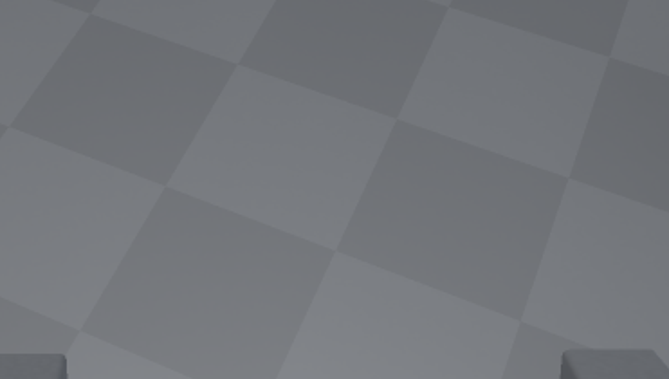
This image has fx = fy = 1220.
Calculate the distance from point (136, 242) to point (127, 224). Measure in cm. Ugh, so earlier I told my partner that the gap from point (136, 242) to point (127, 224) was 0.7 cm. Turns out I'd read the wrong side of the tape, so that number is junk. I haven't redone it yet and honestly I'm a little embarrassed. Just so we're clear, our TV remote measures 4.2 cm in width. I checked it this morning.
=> The vector from point (136, 242) to point (127, 224) has a length of 0.3 cm.
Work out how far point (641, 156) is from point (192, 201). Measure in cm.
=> The vector from point (641, 156) to point (192, 201) has a length of 6.5 cm.
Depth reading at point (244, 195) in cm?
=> Point (244, 195) is at a depth of 17.1 cm.
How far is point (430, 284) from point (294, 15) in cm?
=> In the real scene, point (430, 284) and point (294, 15) are separated by 5.2 cm, point to point.
